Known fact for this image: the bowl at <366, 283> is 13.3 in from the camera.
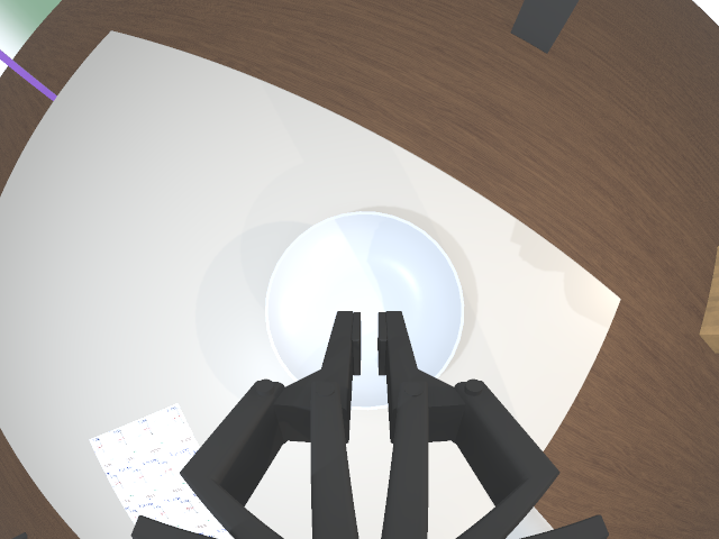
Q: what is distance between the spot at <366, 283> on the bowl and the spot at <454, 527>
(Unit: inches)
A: 12.3 in
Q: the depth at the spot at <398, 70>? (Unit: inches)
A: 43.9 in
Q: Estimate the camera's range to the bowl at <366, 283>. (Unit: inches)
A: 13.3 in
